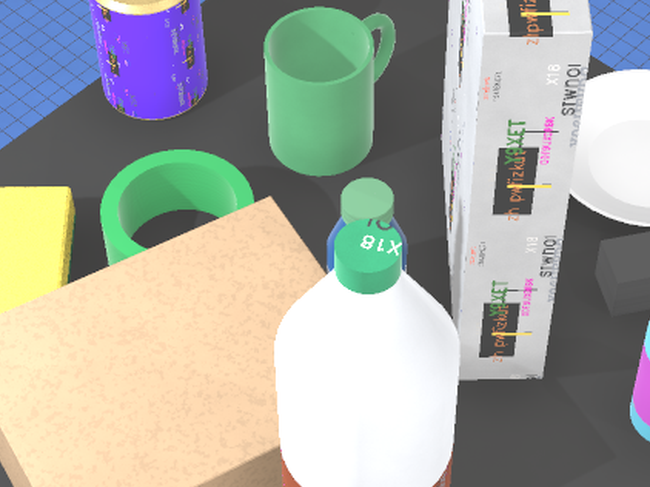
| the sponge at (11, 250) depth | 1134 mm |
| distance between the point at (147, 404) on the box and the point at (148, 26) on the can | 292 mm |
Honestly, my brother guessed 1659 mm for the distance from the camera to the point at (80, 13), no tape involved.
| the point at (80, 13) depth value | 2648 mm |
